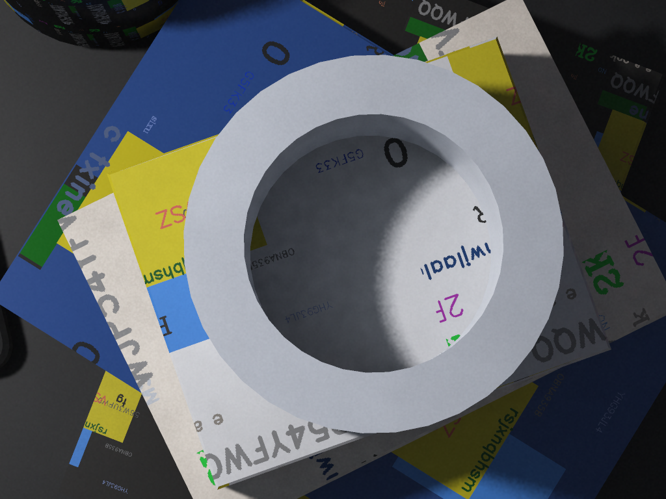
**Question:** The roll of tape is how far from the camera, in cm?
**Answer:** 61.7

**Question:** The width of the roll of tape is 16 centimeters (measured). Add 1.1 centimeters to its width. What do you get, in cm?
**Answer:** 17.1

